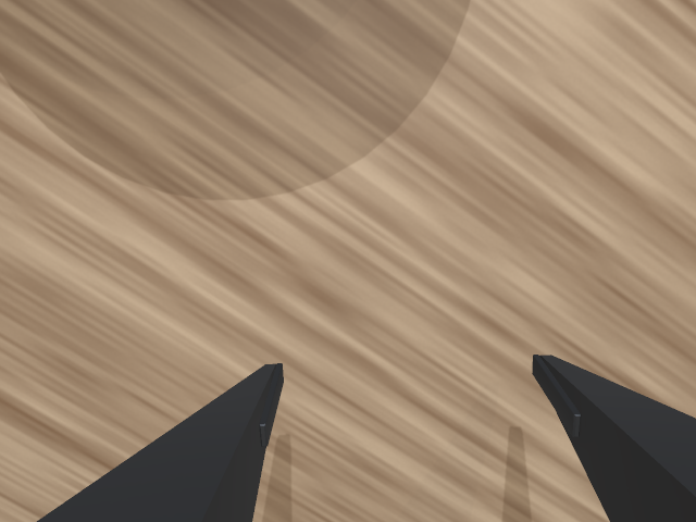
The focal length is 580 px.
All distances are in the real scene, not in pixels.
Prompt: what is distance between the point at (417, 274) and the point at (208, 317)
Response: It comes to 5.5 cm.

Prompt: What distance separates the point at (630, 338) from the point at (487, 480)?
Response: ~5.5 cm

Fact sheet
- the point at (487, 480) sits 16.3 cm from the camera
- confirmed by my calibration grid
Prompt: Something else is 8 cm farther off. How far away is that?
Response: It works out to 24.3 cm.

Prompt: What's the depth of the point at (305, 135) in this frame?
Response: 13.8 cm from the camera.

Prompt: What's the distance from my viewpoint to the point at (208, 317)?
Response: 15.1 cm from the camera.

